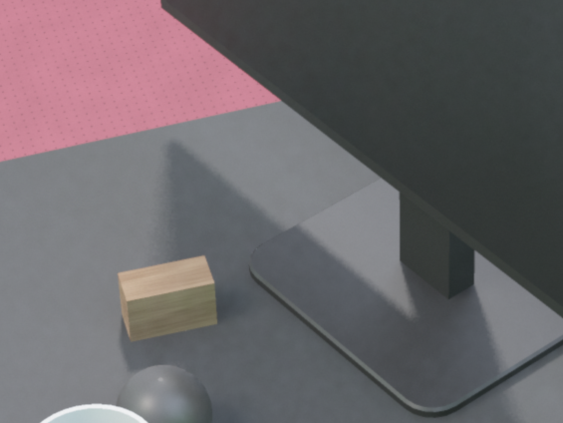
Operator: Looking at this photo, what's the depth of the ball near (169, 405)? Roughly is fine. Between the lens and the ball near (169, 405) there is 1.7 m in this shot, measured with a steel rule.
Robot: 1.7 m
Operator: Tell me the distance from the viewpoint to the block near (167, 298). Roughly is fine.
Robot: approx. 1.8 m
